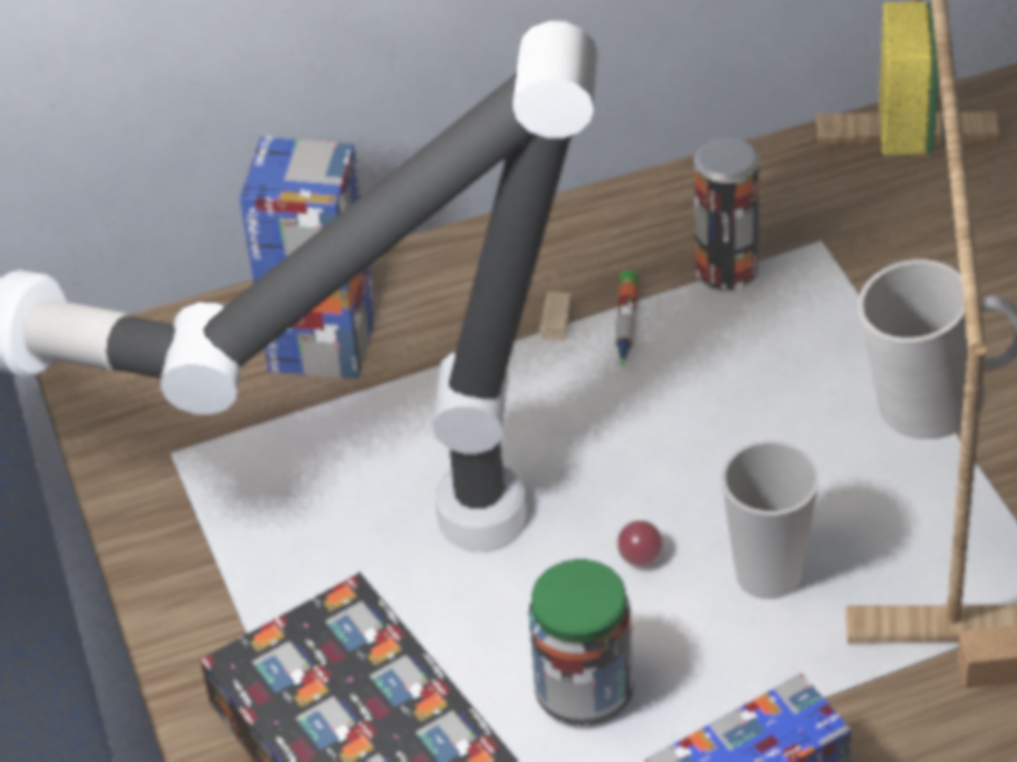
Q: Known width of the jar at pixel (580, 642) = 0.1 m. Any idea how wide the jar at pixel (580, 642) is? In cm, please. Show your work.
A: True size ~ 10.0 cm (given)
There's nothing to calculate: the width is 10.0 cm.
